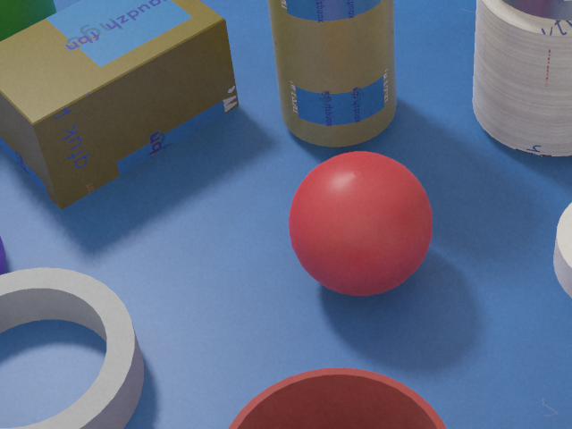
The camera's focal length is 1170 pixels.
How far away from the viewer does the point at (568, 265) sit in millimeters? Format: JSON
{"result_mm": 535}
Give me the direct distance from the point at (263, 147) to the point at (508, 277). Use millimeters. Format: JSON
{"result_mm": 155}
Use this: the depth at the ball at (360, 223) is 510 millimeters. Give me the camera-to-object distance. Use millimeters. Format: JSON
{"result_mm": 510}
